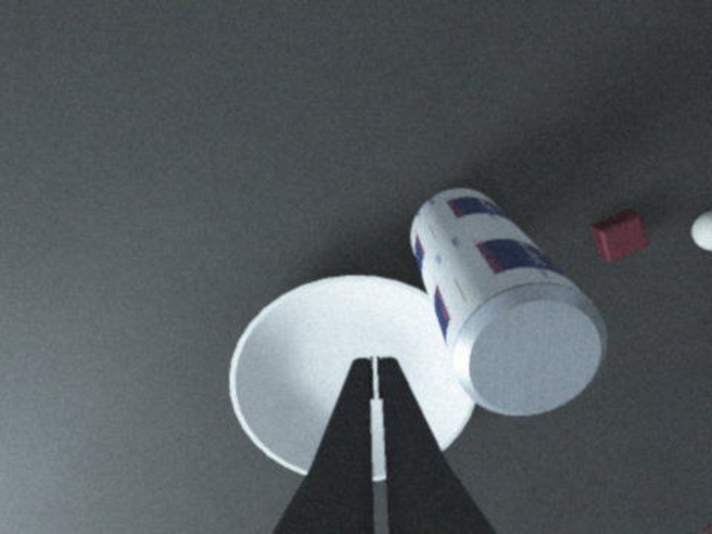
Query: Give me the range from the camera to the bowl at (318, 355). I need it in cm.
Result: Approx. 31.8 cm
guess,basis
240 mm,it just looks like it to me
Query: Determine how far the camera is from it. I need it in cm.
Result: Approx. 31.8 cm
